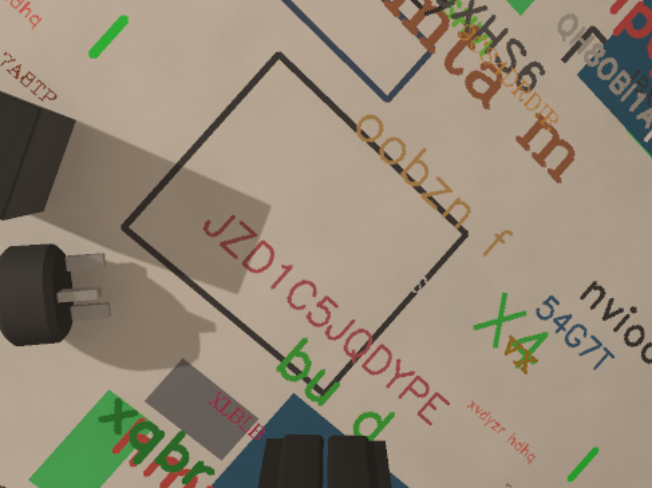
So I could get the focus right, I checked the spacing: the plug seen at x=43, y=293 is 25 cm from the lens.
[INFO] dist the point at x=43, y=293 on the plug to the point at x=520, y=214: 22 cm
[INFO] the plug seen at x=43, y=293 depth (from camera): 25 cm
